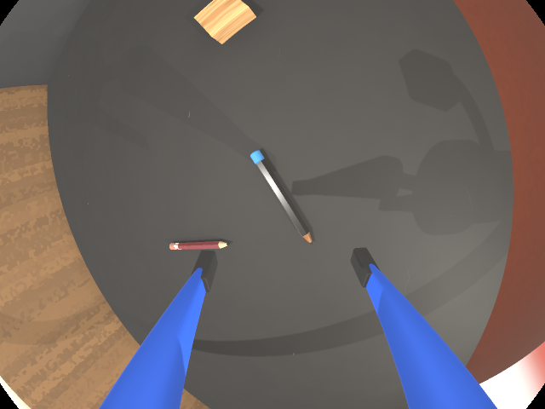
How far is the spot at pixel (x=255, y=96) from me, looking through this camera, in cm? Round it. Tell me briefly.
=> Approximately 17 cm.
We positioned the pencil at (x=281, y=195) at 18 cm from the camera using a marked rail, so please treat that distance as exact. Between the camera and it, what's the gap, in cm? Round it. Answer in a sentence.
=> That's 18 cm.
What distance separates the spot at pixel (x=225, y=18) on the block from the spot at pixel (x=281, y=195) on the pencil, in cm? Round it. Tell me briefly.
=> 18 cm
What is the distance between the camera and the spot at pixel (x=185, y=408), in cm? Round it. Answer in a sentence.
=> That's 51 cm.
